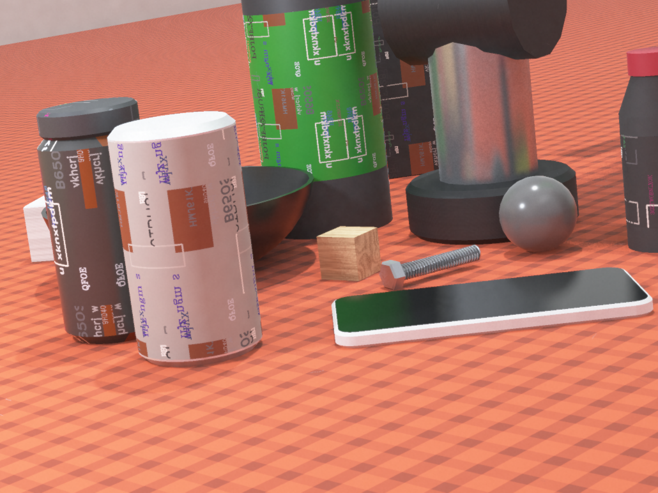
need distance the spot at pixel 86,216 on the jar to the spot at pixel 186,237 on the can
Approx. 8.3 centimeters.

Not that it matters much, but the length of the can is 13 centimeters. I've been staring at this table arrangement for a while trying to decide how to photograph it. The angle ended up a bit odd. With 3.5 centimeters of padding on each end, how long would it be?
20 centimeters.

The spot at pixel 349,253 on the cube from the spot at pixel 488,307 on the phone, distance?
Approx. 14.1 centimeters.

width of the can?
Approx. 6.5 centimeters.

